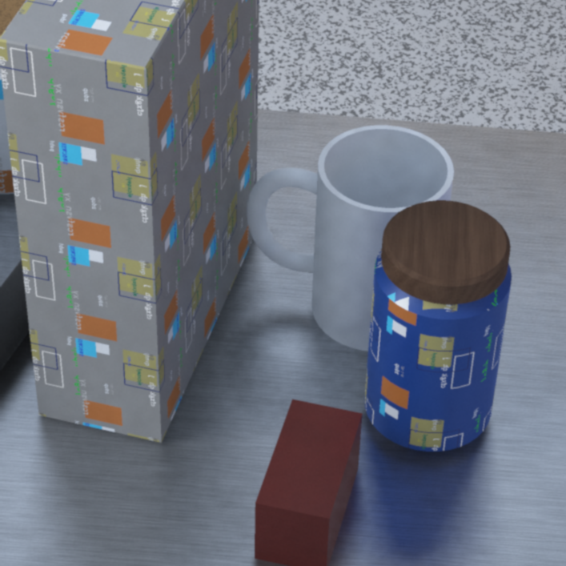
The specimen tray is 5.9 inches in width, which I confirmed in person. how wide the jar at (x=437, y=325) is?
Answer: Just about 2.5 inches.
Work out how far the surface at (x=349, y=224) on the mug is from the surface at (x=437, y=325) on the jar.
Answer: I'd say 3.4 inches.
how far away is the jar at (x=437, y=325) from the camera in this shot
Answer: Depth: 31 inches.
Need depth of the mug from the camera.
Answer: It's about 33.4 inches away.
